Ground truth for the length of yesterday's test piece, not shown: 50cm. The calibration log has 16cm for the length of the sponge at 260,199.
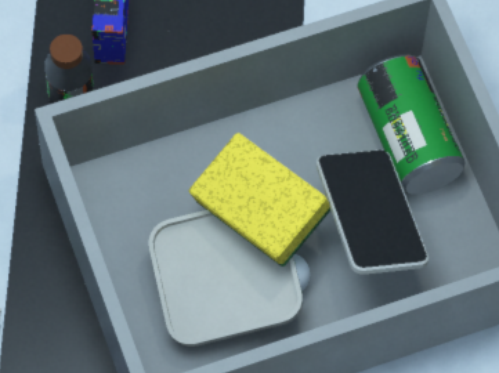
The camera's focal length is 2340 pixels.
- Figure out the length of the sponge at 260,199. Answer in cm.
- 16cm
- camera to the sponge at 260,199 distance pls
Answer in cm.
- 293cm
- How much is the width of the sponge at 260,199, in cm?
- 10cm
